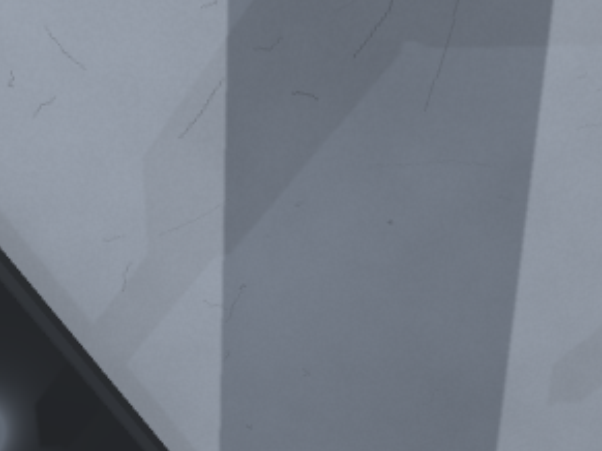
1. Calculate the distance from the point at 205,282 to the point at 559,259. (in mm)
74 mm
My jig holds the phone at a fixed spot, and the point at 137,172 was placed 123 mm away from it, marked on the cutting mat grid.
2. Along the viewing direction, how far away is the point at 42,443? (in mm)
120 mm
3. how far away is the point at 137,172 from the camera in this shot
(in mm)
123 mm
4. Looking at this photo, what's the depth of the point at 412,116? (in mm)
130 mm
